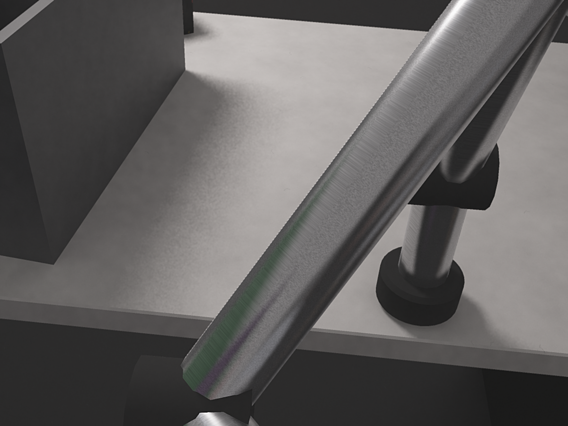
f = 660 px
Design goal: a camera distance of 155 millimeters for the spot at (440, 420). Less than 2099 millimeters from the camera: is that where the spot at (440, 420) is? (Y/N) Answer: Y
